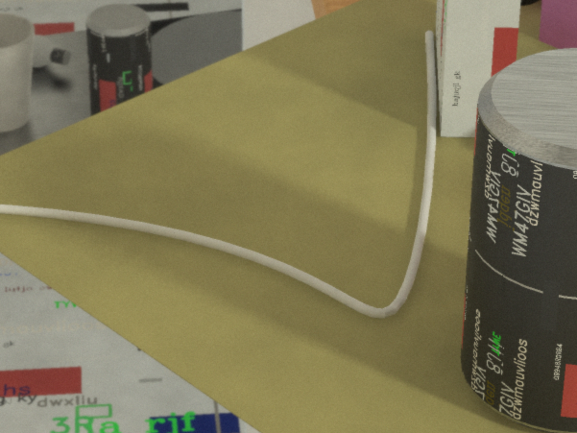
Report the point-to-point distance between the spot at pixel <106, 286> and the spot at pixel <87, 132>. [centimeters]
11 cm.
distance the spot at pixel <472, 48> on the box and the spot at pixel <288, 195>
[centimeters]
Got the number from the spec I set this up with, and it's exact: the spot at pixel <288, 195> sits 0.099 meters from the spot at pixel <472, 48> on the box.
9.9 cm.
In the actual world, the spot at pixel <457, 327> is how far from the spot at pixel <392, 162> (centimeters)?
11.8 cm.
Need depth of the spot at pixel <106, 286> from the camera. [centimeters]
78.4 cm.
